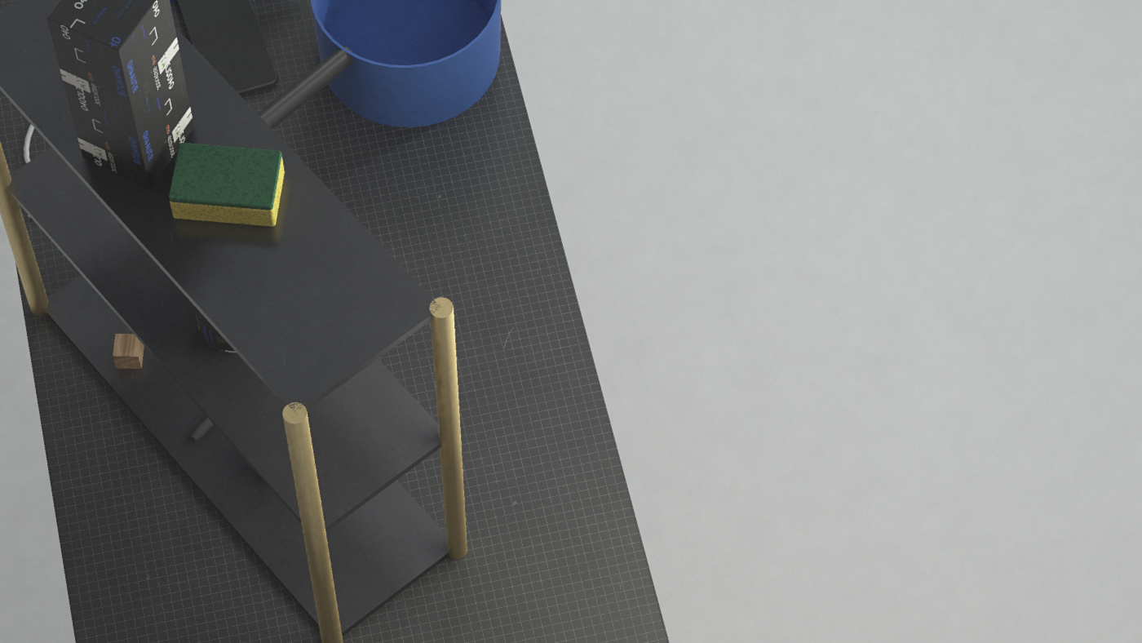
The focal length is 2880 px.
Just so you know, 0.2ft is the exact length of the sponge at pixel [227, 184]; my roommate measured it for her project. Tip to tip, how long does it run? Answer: 0.2ft
